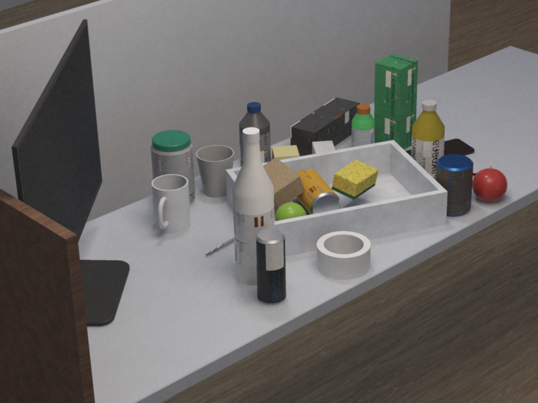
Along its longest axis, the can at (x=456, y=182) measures 13 cm.
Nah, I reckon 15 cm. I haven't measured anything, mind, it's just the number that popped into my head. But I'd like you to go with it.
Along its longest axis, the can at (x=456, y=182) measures 13 cm.
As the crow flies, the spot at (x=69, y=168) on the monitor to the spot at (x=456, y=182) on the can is 78 cm.
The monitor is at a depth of 233 cm.
